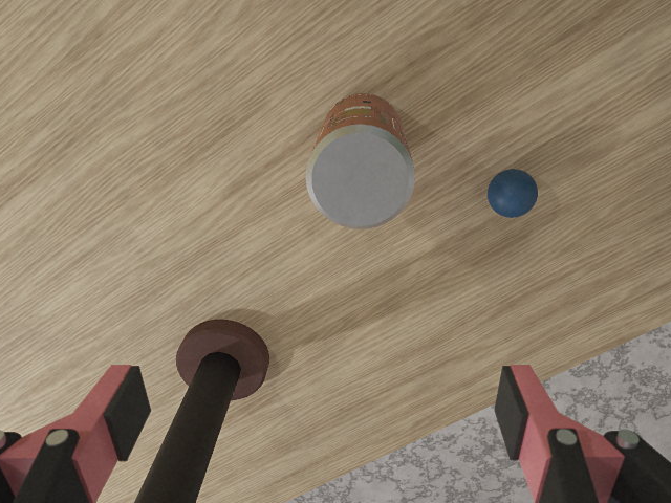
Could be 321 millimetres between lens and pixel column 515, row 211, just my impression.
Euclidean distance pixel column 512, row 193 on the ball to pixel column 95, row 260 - 376 millimetres
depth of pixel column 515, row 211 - 384 millimetres
